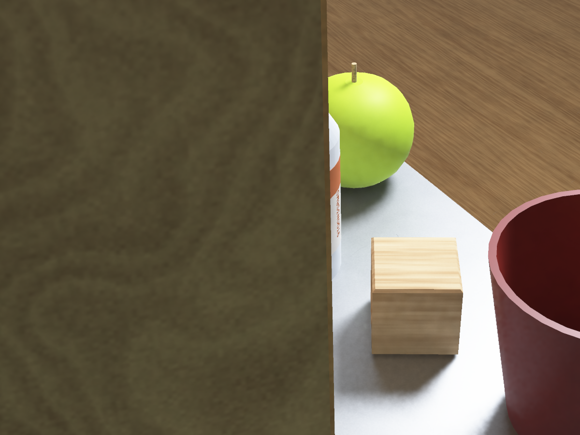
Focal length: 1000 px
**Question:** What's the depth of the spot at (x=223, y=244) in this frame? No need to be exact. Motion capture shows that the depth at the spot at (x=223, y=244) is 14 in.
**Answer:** 14 in

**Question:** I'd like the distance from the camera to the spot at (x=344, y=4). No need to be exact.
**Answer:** about 126 in

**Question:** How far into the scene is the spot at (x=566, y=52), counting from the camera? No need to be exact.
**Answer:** about 114 in

